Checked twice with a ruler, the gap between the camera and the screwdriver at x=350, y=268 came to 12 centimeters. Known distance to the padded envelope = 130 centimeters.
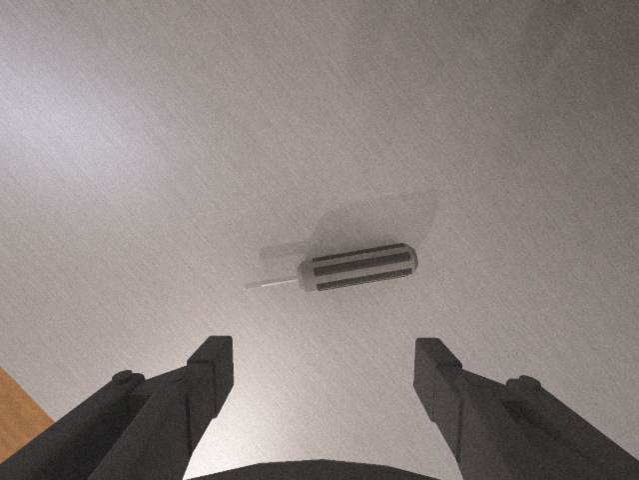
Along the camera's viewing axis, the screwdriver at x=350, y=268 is 12 centimeters out.
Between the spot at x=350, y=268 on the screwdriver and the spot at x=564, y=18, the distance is 16.3 centimeters.
